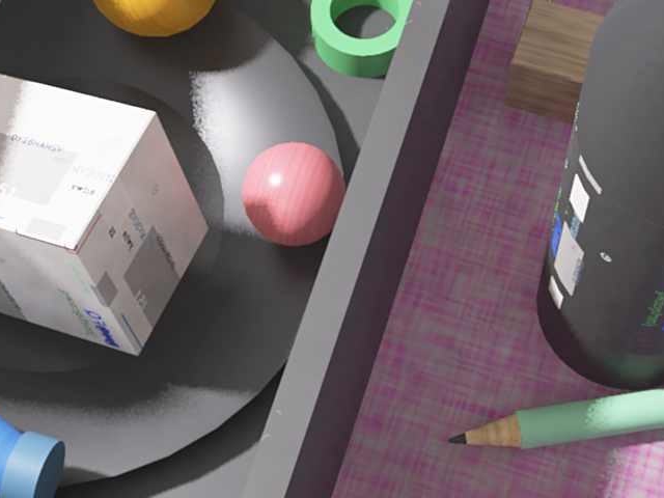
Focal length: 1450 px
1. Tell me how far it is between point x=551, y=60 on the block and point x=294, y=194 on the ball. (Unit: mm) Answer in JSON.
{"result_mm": 133}
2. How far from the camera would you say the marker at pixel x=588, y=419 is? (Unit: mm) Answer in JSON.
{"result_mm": 577}
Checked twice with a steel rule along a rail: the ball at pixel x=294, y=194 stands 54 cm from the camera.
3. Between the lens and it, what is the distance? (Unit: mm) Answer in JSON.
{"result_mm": 540}
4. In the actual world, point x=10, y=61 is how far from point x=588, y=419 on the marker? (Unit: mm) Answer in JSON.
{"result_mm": 286}
